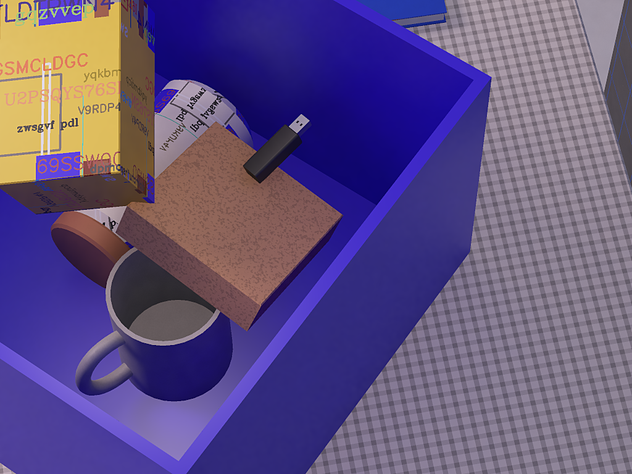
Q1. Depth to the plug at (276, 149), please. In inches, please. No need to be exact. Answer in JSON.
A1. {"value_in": 48}

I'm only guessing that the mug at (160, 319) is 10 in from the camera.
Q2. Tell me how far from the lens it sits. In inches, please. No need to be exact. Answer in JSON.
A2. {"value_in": 51}

